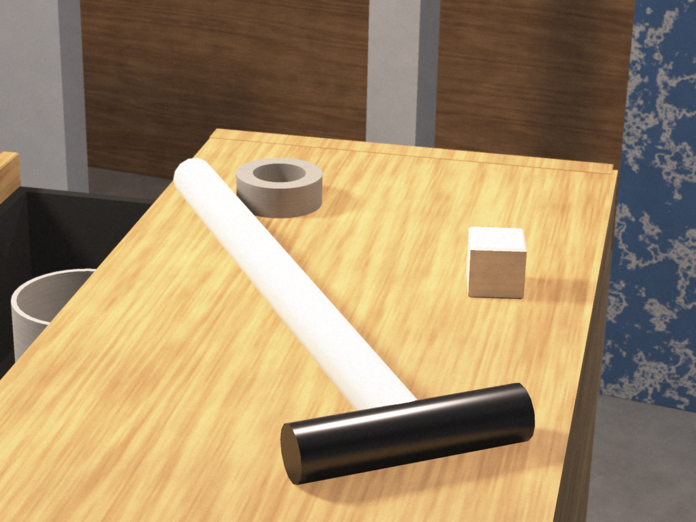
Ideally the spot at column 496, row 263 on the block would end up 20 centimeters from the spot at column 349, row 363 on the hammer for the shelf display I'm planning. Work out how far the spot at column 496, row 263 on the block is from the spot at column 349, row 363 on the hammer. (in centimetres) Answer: 14.4 cm.
